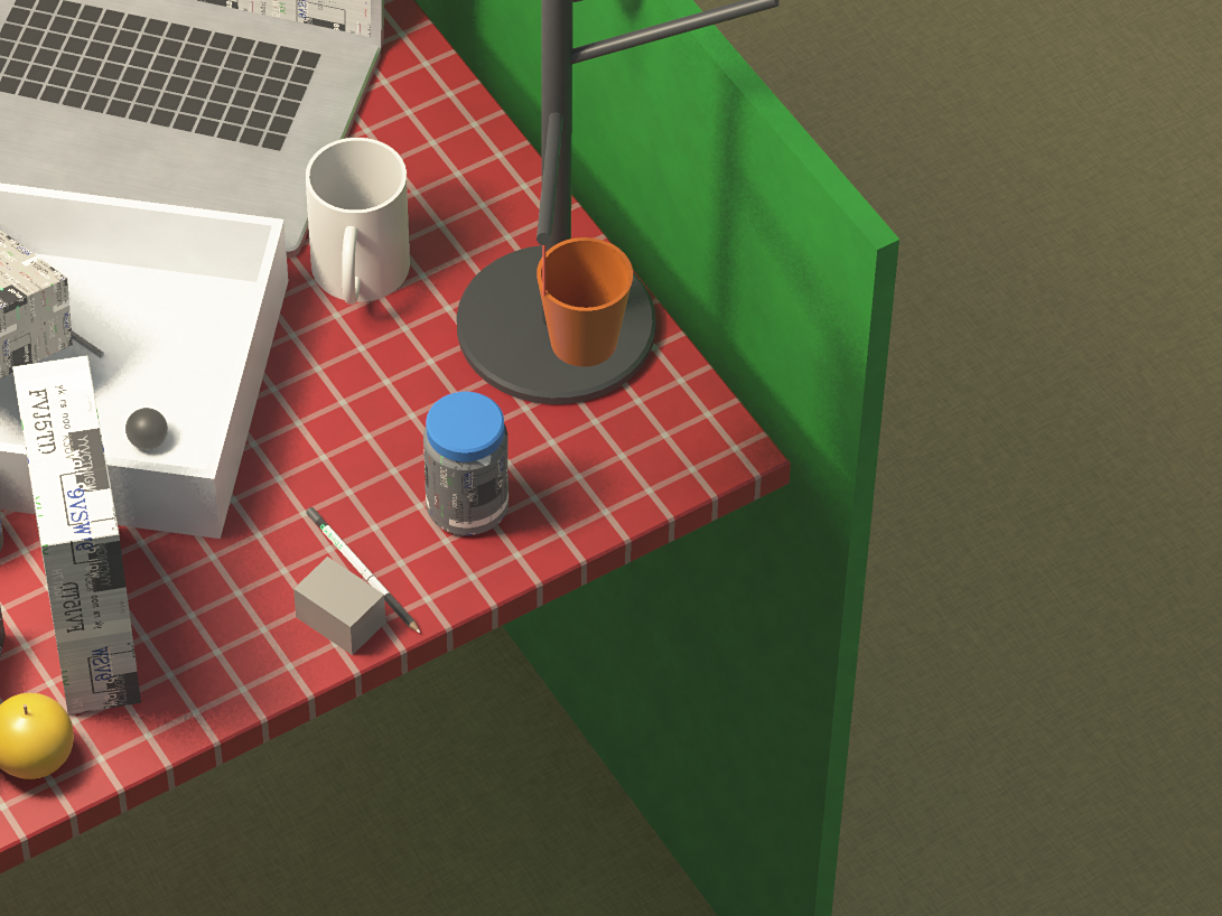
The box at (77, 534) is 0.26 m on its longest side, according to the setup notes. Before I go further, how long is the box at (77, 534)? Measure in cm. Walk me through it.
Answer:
True size ~ 26.0 cm (given)
There's nothing to calculate: the length is 26.0 cm.
